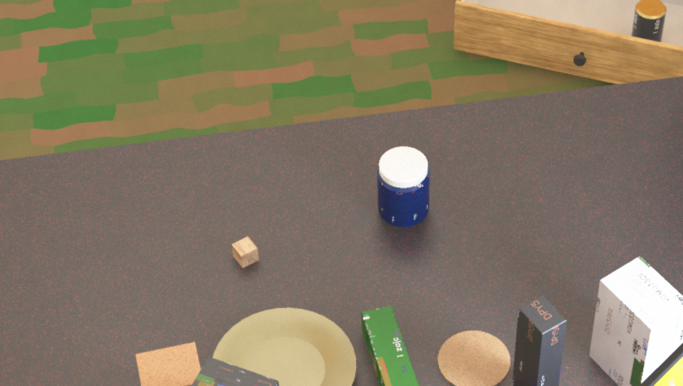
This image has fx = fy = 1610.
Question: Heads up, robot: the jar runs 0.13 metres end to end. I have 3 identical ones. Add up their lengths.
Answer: 0.39 metres

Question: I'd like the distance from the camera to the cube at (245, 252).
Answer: roughly 2.54 metres

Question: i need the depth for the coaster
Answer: roughly 2.43 metres

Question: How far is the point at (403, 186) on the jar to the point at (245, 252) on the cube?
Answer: roughly 0.27 metres

